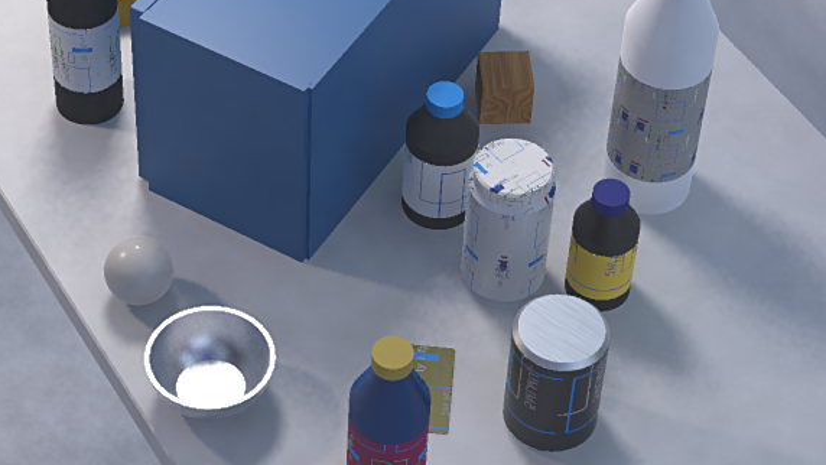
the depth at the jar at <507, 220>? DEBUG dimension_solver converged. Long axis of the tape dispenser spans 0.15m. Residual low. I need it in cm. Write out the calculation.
Real size ≈ 14.0 cm
Endpoints: (500, 301), (516, 138)
Apparent size = sqrt((516 - 500)^2 + (301 - 138)^2) = 164 px
Focal length ≈ 2340 px
Distance from the camera = focal length * real size / apparent size = 2340 * 14.0 / 164 = 199.8 cm
